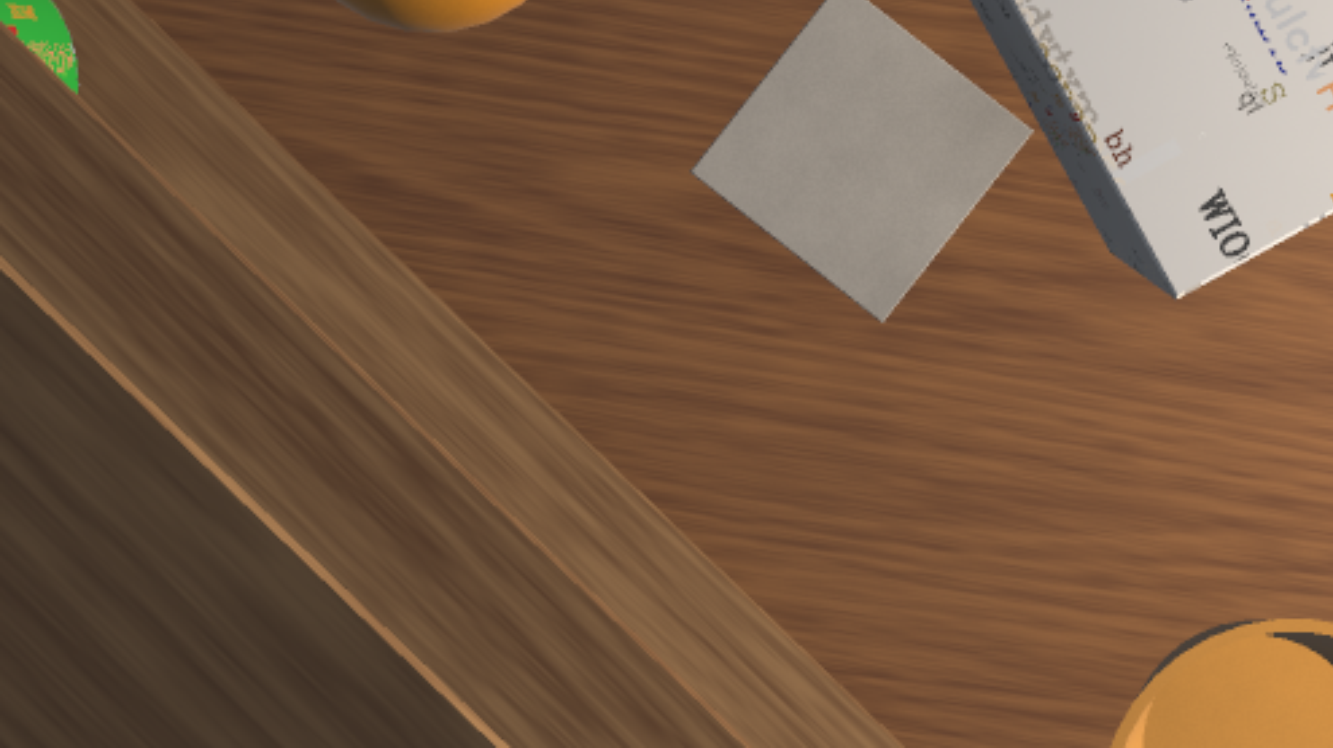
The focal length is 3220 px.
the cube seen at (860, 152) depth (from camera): 29.8 inches
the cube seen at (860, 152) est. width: 2.3 inches
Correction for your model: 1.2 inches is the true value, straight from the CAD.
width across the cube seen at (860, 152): 1.2 inches
